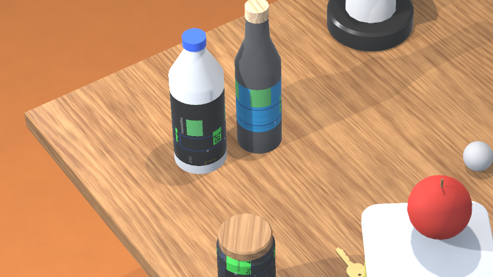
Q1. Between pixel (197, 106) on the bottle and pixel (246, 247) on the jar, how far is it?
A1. 0.24 metres

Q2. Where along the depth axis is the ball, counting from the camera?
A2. 1.96 metres

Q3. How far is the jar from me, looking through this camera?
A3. 1.72 metres

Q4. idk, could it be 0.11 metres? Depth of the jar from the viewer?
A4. 1.72 metres

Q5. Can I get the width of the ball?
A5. 0.04 metres

